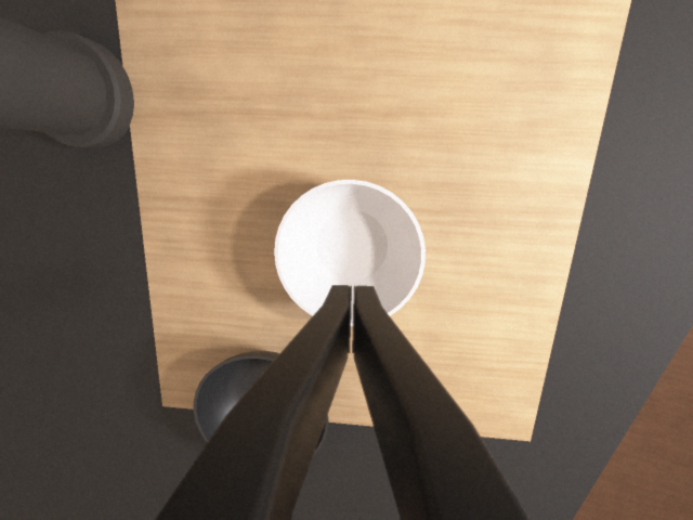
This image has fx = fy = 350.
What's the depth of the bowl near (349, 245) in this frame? 322 millimeters.
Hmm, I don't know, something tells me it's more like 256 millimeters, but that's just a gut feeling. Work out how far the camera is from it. 322 millimeters.
